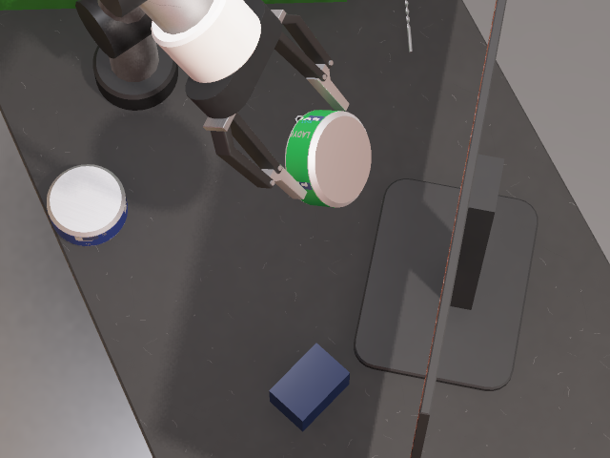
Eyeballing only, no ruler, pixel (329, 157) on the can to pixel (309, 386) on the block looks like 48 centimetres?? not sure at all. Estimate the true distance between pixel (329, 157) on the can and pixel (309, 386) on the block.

36 centimetres.

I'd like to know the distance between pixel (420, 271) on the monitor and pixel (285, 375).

19 centimetres.

